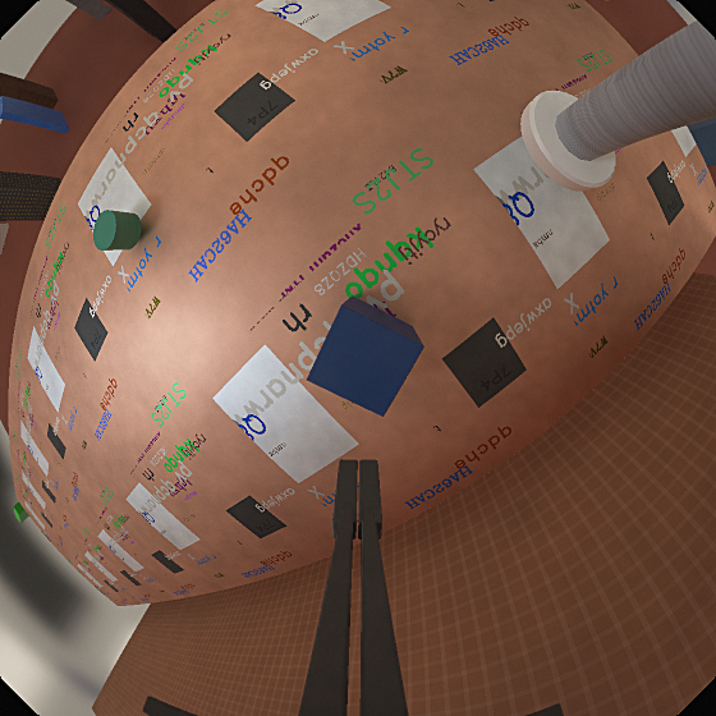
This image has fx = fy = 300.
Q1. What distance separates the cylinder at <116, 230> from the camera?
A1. 17.8 cm

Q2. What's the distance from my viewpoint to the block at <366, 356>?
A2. 16.2 cm

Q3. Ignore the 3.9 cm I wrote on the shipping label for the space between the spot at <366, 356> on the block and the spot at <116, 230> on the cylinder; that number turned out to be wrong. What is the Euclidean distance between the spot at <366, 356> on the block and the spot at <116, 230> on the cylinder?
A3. 23.5 cm

